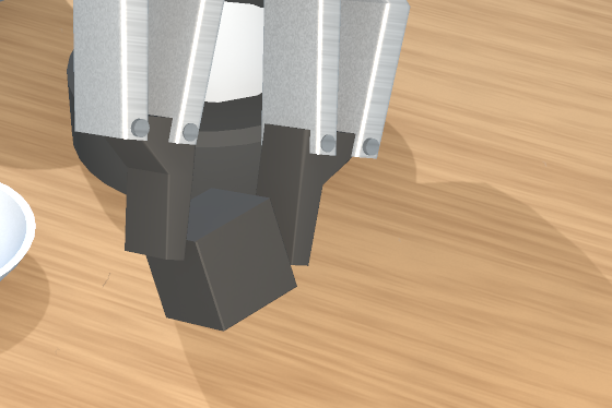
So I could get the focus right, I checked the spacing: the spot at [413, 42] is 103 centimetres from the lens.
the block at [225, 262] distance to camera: 66 centimetres
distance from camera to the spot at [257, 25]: 93 centimetres
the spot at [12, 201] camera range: 93 centimetres
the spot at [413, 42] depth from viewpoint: 103 centimetres
